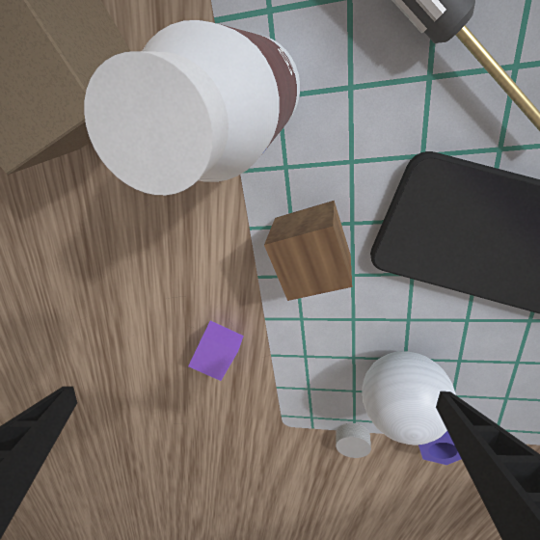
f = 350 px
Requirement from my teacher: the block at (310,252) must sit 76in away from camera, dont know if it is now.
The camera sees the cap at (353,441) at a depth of 11.3in.
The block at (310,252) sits 7in from the camera.
